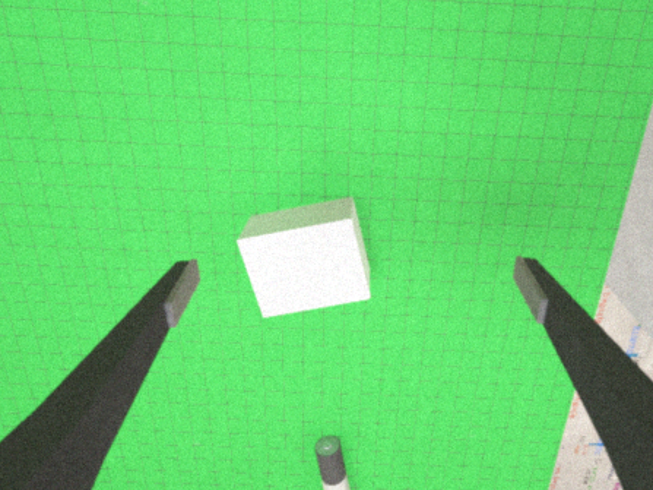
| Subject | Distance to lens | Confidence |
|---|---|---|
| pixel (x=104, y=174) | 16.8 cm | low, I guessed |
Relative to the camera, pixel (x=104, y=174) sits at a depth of 28.3 cm.
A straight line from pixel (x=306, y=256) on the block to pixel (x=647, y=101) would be 19.9 cm long.
